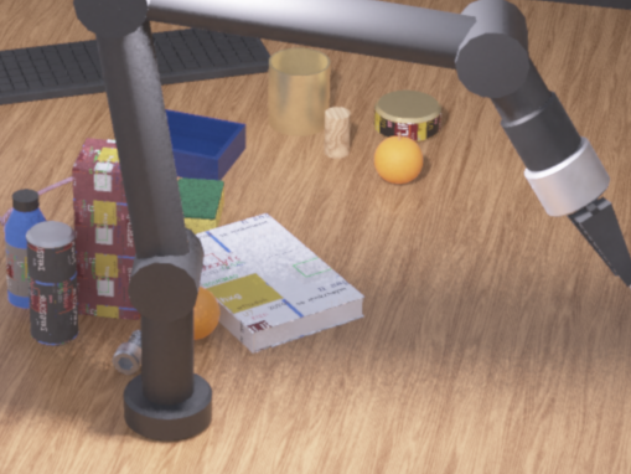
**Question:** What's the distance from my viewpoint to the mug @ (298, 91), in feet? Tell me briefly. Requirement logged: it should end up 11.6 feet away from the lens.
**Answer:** Around 10.5 feet.

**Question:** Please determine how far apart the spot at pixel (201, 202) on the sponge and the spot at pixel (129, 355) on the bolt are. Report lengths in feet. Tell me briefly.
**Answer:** Roughly 1.1 feet in a straight line.

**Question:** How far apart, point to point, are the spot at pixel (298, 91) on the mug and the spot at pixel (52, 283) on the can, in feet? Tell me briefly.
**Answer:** Estimated: 1.8 feet.

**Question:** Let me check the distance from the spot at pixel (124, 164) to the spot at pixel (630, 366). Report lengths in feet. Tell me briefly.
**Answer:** Estimated: 2.1 feet.

